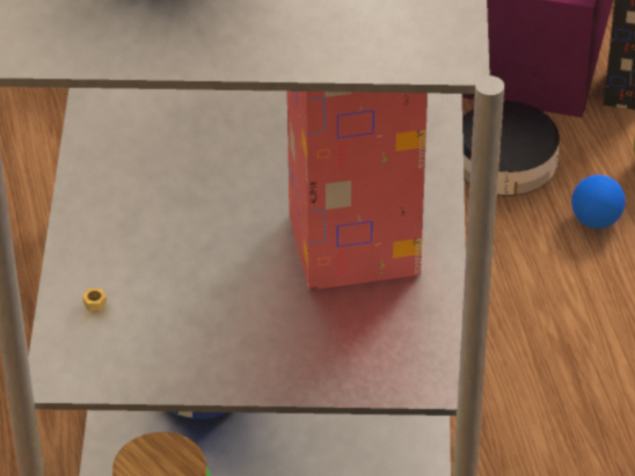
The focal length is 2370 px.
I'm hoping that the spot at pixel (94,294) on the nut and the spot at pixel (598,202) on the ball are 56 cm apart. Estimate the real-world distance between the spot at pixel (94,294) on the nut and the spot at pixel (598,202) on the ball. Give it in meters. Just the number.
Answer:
0.53
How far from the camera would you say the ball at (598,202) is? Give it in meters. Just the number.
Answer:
1.87
